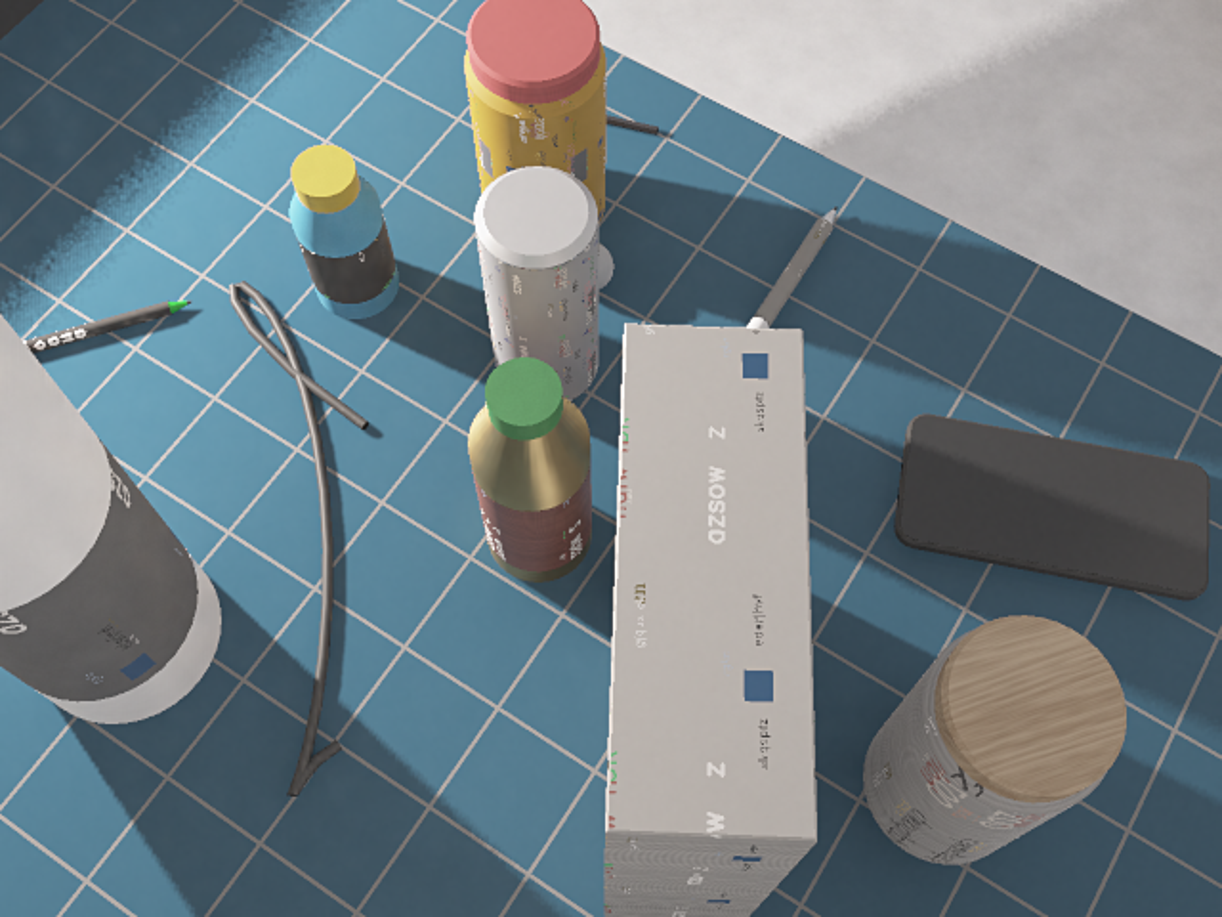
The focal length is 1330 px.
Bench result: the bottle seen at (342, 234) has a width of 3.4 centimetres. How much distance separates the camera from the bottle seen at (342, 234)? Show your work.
Actual size ≈ 3.4 cm (as stated)
Edges: (301, 245), (382, 218)
Size in the image = sqrt((382 - 301)^2 + (245 - 218)^2) = 85 px
Distance from the camera = focal length * actual size / size in the image = 1330 * 3.4 / 85 = 53.2 cm
